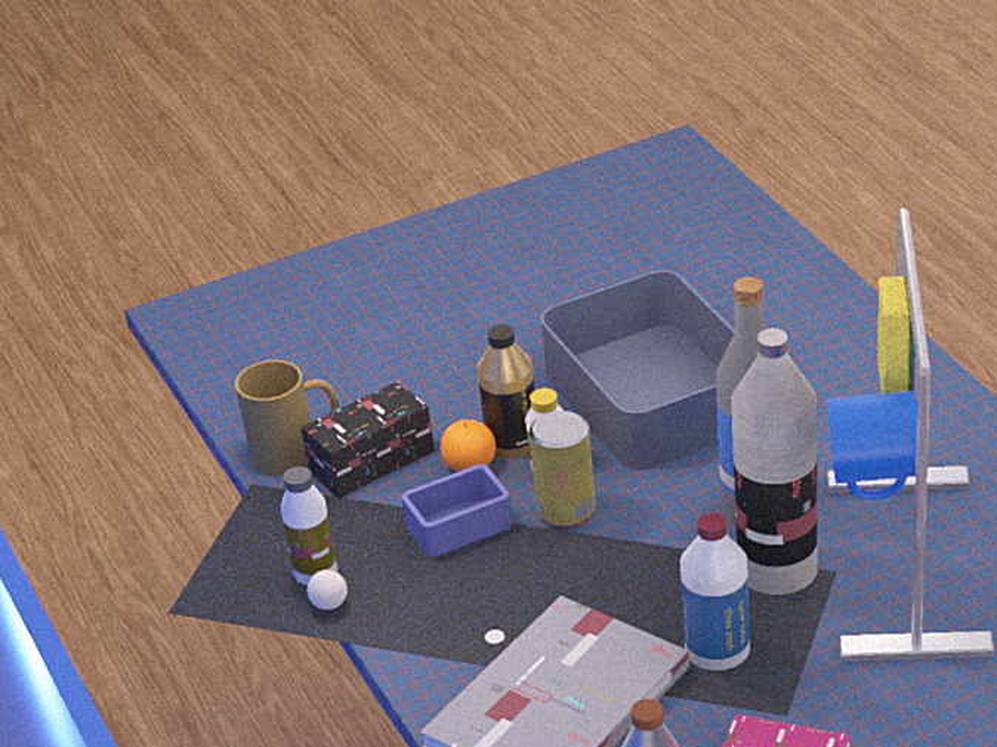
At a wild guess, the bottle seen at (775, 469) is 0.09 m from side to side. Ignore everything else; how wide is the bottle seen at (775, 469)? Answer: 0.08 m
